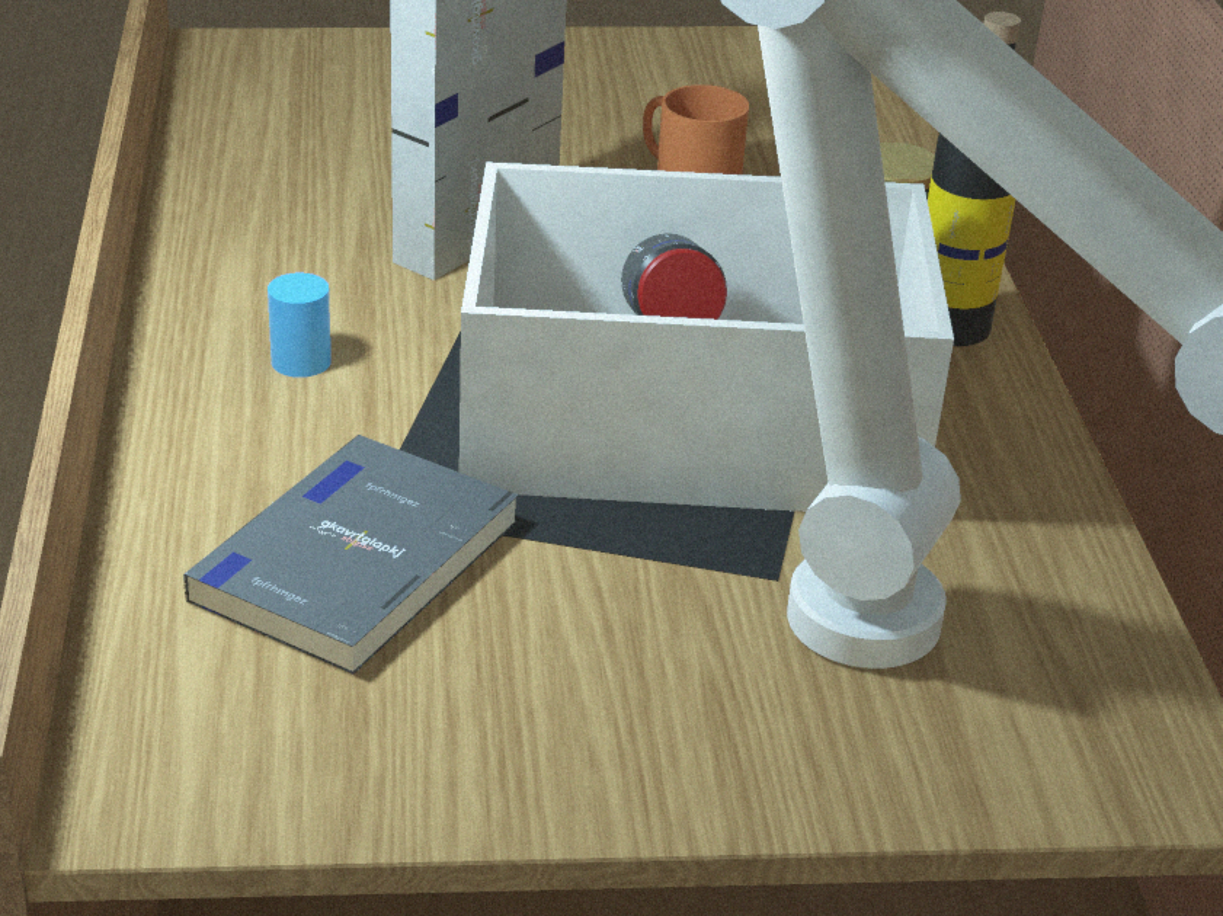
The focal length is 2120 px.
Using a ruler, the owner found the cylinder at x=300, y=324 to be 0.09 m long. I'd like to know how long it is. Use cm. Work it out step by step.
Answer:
Real span ≈ 9.0 cm (given)
No estimate is needed, so the answer is 9.0 cm.
